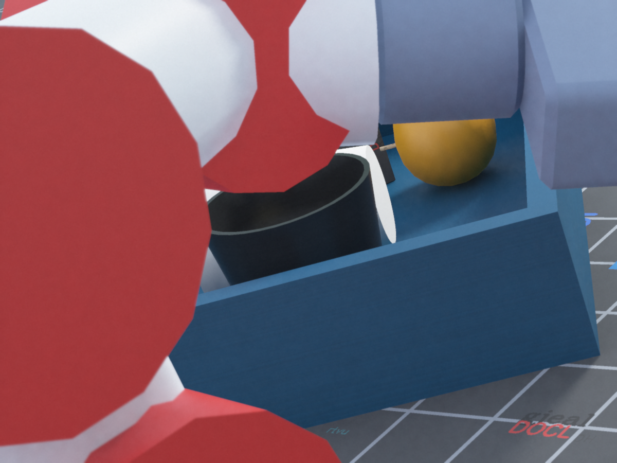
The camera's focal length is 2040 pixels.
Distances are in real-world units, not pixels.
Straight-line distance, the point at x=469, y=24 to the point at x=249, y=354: 28.5 cm.
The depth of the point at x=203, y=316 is 95.8 cm.
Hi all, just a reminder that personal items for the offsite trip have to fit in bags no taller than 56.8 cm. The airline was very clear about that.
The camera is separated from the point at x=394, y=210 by 119.7 cm.
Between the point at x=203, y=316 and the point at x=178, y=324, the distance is 47.6 cm.
